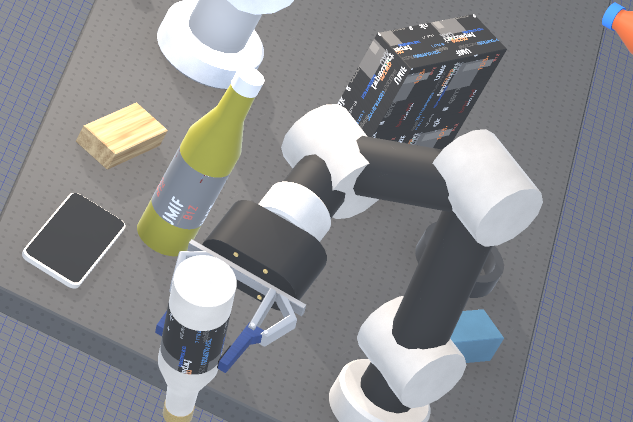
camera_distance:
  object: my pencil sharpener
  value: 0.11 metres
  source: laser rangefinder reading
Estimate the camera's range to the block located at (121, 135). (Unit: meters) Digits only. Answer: 4.38
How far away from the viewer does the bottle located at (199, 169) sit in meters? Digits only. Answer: 4.23
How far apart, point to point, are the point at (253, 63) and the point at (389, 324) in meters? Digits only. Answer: 0.51
